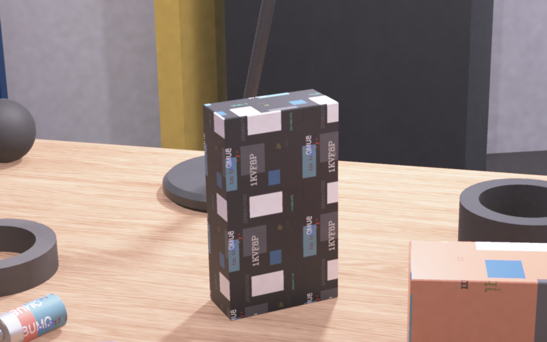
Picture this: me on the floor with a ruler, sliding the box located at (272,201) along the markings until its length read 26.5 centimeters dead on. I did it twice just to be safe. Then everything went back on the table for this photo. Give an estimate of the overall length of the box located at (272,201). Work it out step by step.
True size = 26.5 cm, as given
Answer: 26.5 cm
